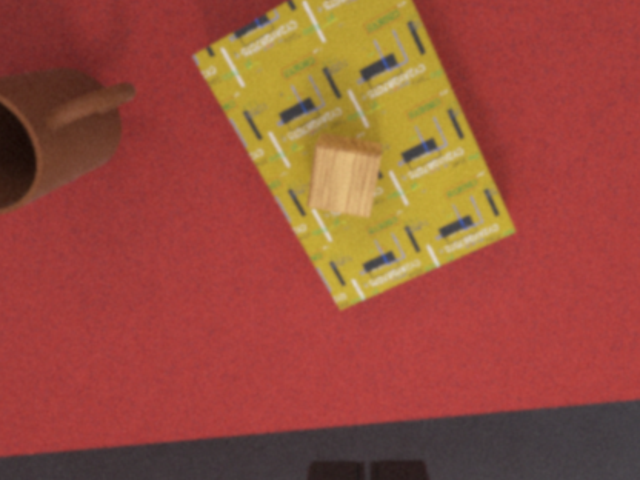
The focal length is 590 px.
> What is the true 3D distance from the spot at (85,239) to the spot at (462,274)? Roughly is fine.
approx 28 centimeters
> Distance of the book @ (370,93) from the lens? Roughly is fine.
I'd say 35 centimeters.
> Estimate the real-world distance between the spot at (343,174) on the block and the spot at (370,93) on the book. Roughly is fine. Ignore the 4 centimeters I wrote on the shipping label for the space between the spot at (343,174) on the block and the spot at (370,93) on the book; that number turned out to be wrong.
That's roughly 6 centimeters.
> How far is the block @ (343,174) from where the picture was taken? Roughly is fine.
Estimated at 33 centimeters.
